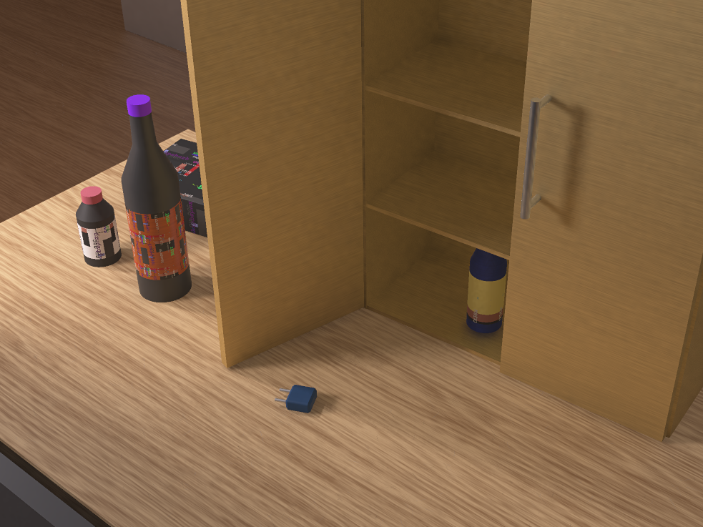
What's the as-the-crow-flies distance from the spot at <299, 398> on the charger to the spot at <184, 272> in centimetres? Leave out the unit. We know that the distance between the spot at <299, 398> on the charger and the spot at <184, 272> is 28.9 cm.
28.9
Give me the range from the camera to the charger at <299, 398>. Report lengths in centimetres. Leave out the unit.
127.2
